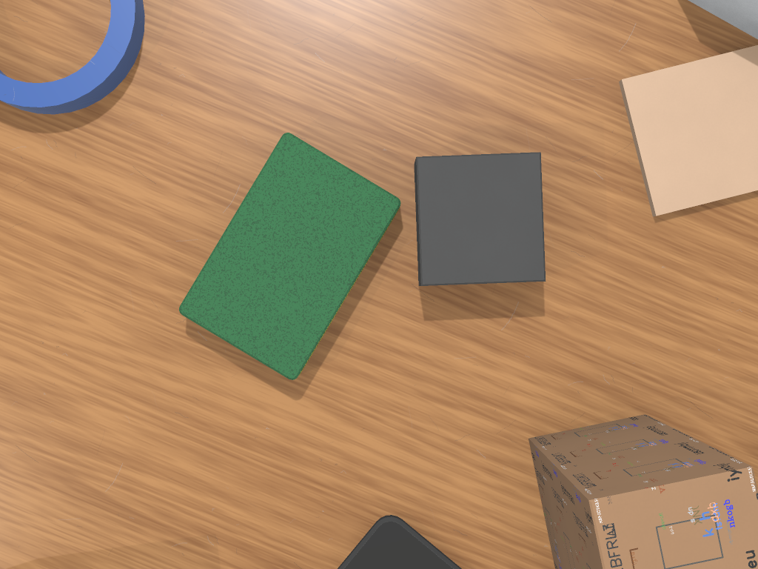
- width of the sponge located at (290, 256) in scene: 0.07 m.
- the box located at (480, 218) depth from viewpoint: 0.568 m.
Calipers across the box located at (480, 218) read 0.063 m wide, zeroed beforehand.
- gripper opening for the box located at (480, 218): 0.063 m.
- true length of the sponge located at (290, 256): 0.107 m.
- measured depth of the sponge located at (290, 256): 0.578 m.
